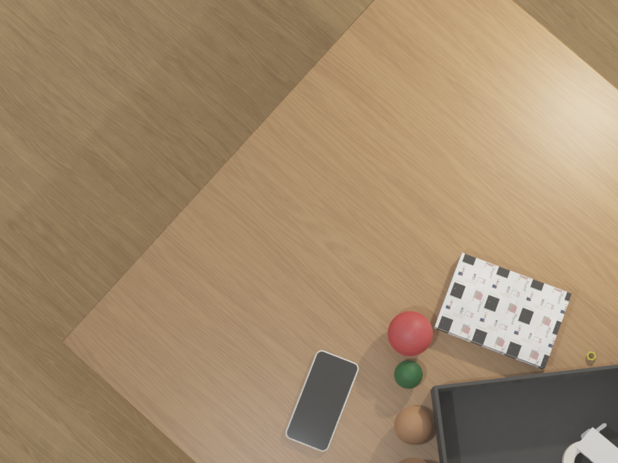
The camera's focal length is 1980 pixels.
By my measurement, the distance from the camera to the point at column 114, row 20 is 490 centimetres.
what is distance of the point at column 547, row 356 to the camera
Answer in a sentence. The depth at the point at column 547, row 356 is 387 centimetres.
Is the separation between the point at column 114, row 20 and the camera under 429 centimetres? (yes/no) no
